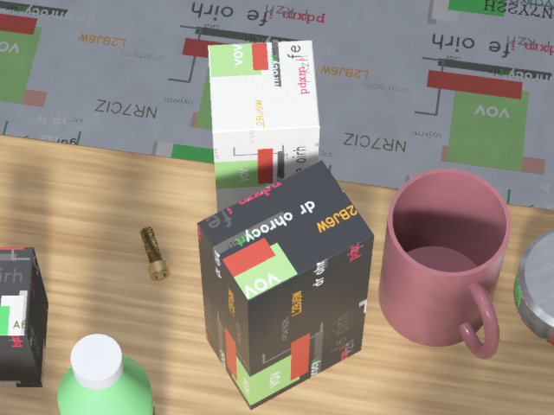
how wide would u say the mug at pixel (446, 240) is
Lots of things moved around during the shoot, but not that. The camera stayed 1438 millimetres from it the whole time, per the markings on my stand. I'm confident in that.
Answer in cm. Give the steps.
Depth ≈ 143.8 cm (from the question)
Edges: (382, 255), (500, 267)
Size in pixels = √((500 − 382)² + (267 − 255)²) = 119 px
Focal length ≈ 1680 px
True size = depth × size in pixels ÷ focal length = 143.8 × 119 ÷ 1680 = 10.2 cm
